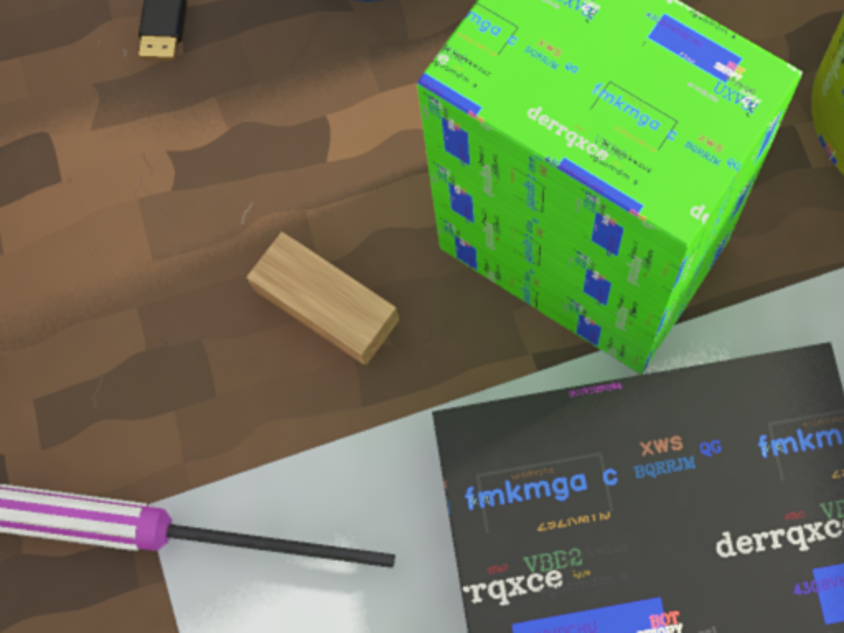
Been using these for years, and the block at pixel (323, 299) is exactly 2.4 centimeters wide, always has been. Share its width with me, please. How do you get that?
Real size ≈ 2.4 cm, as given
So the width is 2.4 cm.
